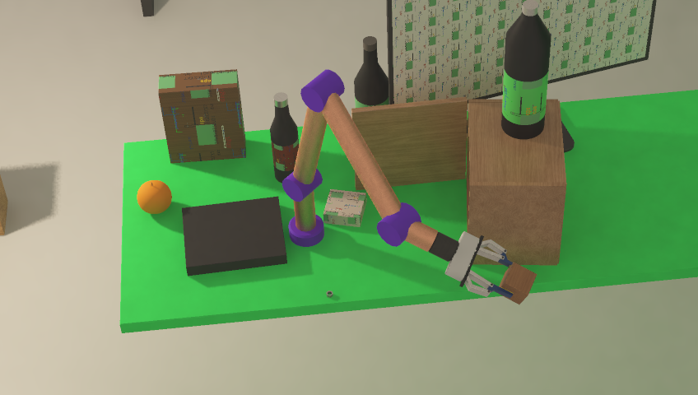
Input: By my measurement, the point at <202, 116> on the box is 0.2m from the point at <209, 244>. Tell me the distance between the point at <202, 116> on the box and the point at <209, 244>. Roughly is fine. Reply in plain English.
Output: It comes to 0.2m.
